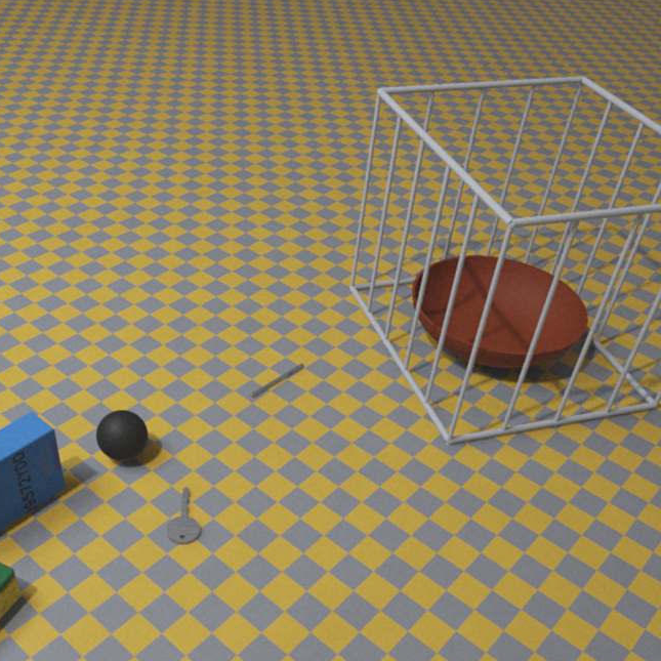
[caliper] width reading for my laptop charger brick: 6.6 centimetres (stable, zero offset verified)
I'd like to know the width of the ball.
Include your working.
Depth ≈ 64.0 cm
Edges: (96, 435), (148, 435)
Size in pixels = 148 - 96 = 52 px
Focal length ≈ 780 px
Real size = depth × size in pixels / focal length = 64.0 × 52 / 780 = 4.3 cm
